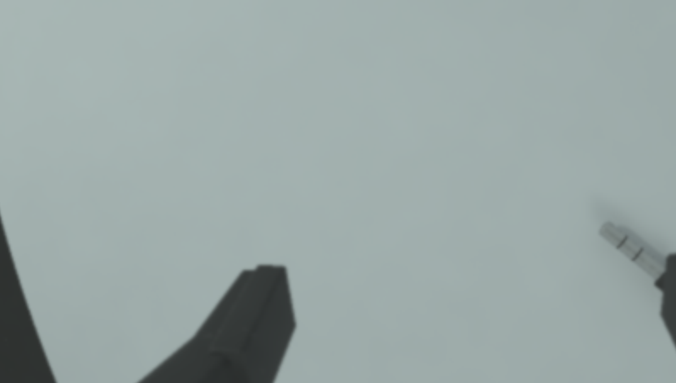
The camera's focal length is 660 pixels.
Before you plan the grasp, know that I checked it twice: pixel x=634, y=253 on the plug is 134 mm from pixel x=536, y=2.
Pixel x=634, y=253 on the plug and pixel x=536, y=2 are 134 mm apart.
